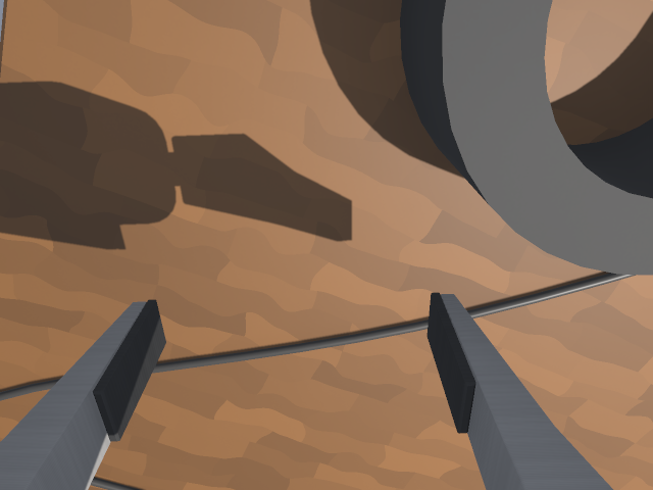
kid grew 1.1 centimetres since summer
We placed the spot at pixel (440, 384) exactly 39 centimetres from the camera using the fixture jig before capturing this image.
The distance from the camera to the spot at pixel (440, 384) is 39 centimetres.
